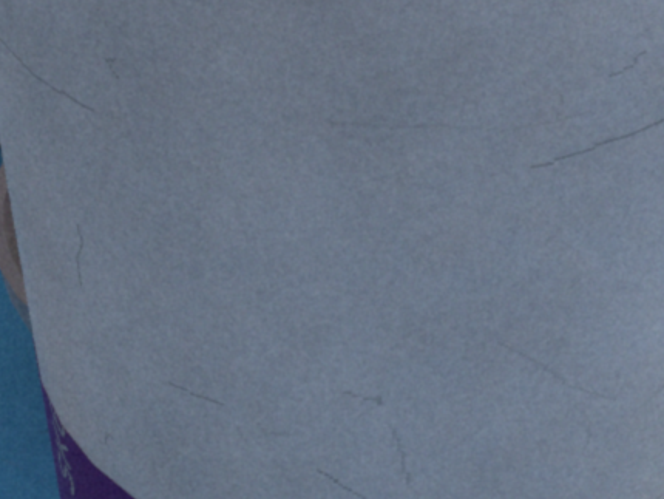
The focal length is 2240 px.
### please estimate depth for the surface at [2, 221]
17.8 inches

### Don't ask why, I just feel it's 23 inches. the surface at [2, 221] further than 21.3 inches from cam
no

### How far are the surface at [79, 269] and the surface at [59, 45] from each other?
1.1 inches

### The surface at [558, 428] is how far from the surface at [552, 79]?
1.7 inches

